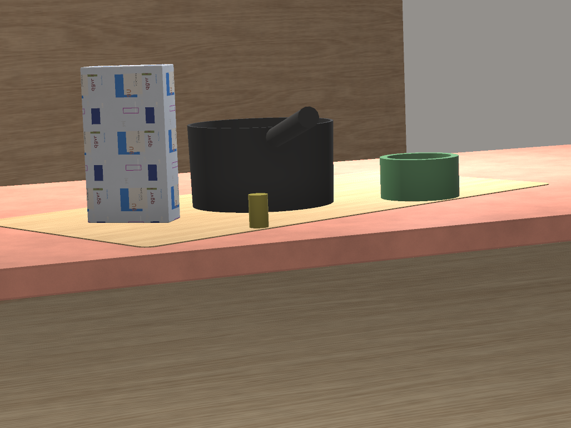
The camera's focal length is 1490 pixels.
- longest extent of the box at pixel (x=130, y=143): 0.17 m
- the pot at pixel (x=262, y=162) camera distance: 1.66 m
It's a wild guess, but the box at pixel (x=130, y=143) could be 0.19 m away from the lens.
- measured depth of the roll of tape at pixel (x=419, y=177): 1.72 m
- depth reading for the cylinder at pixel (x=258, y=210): 1.53 m
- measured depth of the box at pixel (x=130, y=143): 1.6 m
